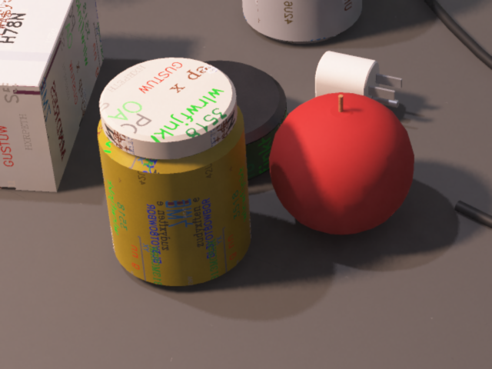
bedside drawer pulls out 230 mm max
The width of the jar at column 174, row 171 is 75 mm.
